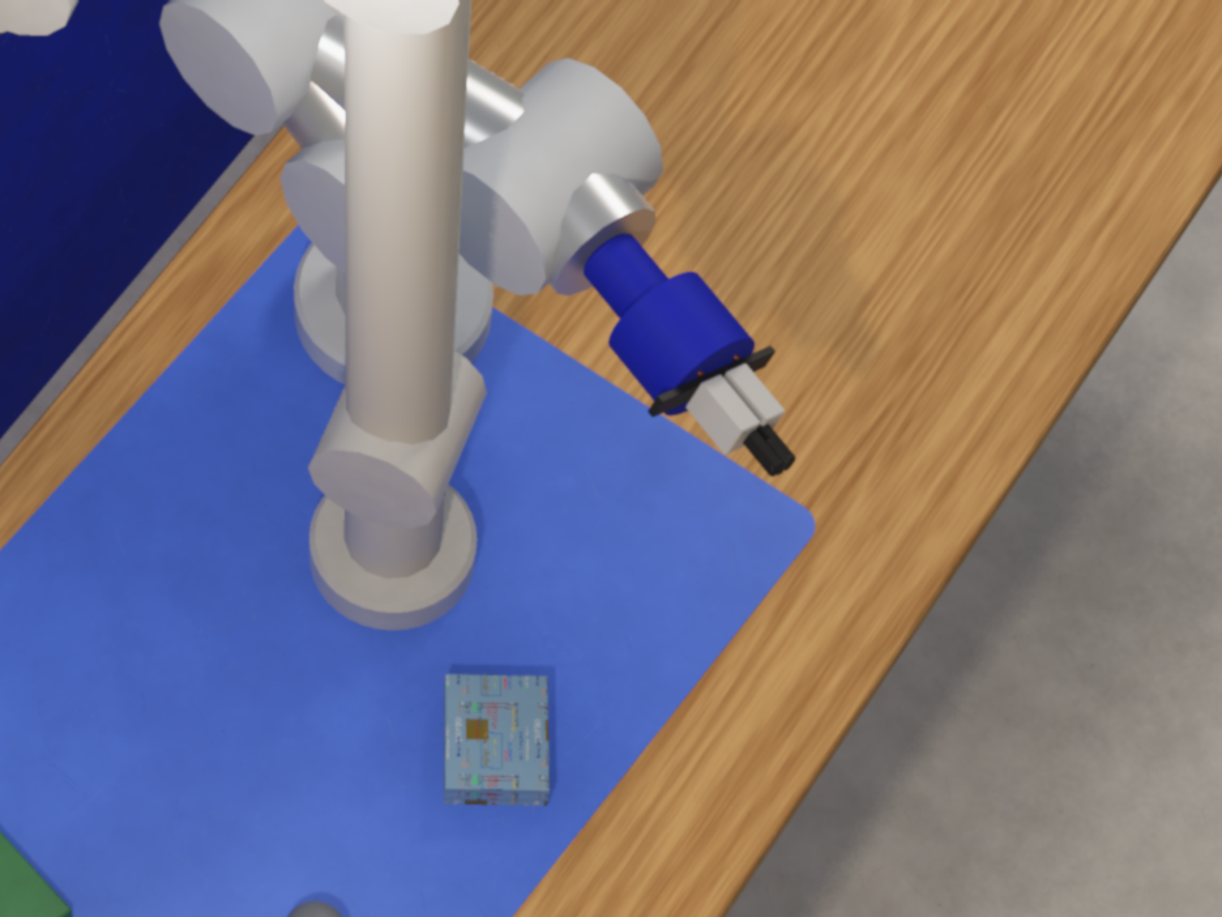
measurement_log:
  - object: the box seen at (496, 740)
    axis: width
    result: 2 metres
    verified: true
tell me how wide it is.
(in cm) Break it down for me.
2 metres can't be right, so I'll go by the picture.
Depth ≈ 231.4 cm
Endpoints: (444, 740), (547, 740)
Apparent span = 547 - 444 = 103 px
Focal length ≈ 3430 px
Actual span = depth × apparent span / focal length = 231.4 × 103 / 3430 = 6.9 cm
